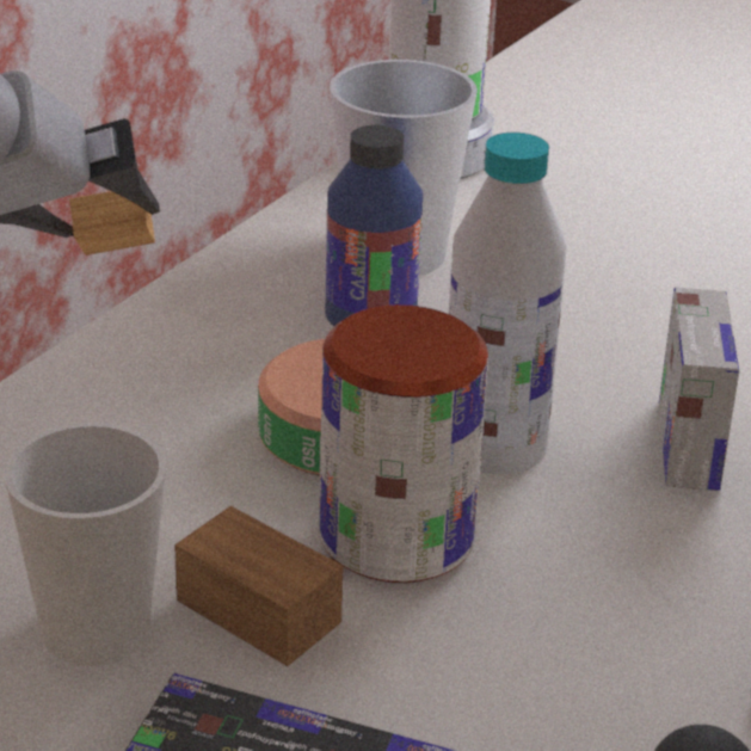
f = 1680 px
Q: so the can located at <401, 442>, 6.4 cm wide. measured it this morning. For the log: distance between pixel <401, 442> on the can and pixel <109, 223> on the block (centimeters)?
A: approximately 19.9 cm
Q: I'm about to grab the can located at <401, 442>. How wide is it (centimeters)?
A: 6.4 cm
